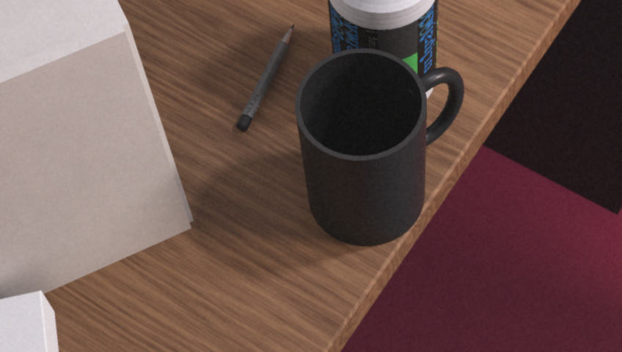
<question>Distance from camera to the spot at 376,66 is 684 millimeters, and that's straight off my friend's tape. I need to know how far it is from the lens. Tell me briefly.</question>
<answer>According to the information above, 684 millimeters.</answer>
